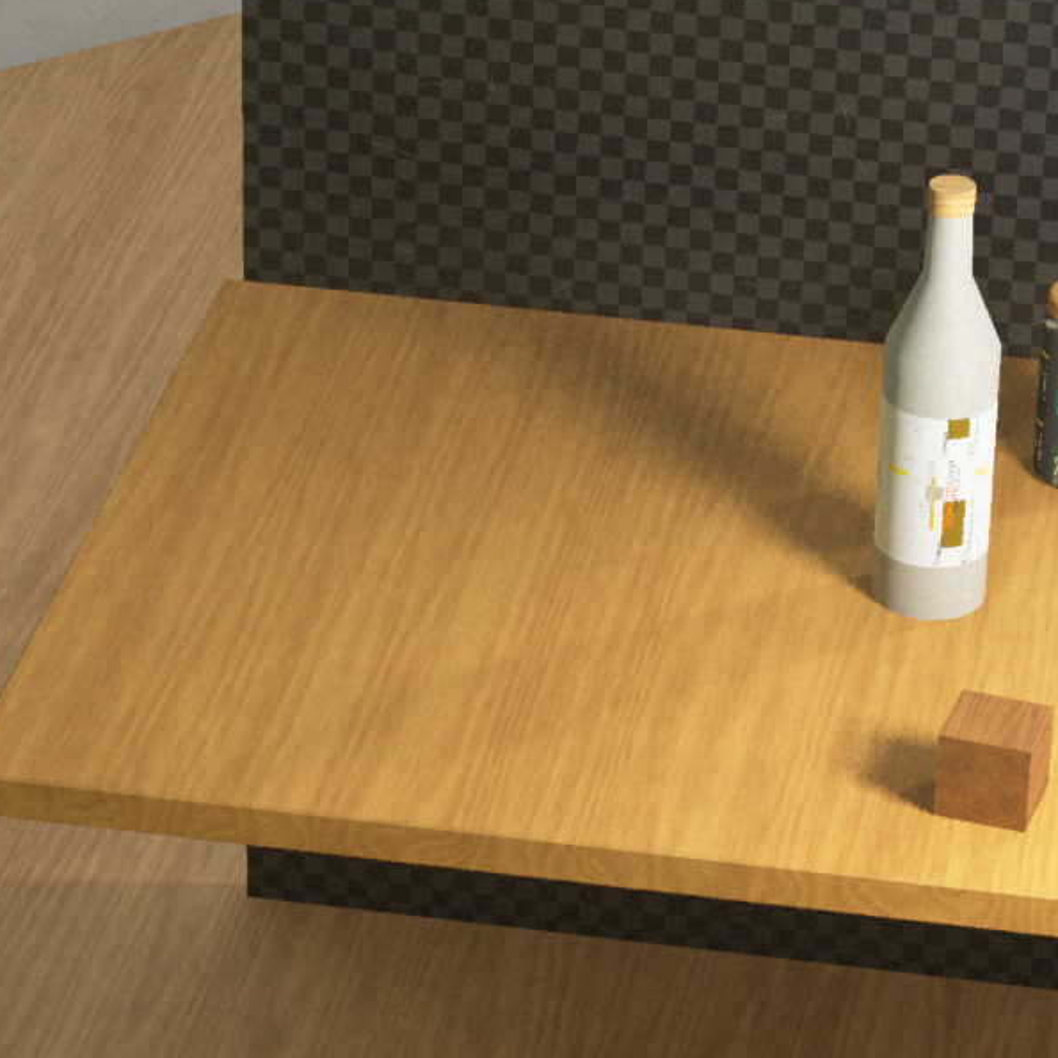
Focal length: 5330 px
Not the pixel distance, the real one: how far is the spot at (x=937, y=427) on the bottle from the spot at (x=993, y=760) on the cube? 0.28 m.
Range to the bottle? 3.47 m.
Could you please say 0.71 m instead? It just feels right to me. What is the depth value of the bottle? 3.47 m.
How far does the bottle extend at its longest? 0.31 m.
